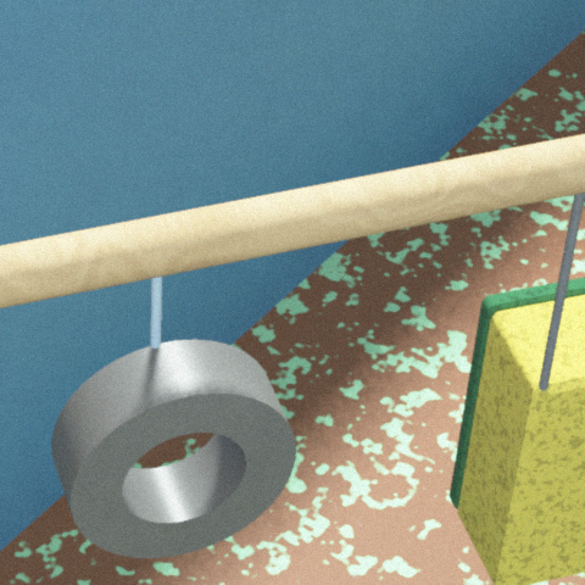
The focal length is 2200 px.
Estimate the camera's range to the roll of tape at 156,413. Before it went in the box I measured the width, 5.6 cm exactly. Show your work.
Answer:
Real size = 5.6 cm (given)
Opposite edges: (66, 497), (276, 401)
Apparent size = sqrt((276 - 66)^2 + (497 - 401)^2) = 231 px
Distance = focal length * real size / apparent size = 2200 * 5.6 / 231 = 53.3 cm
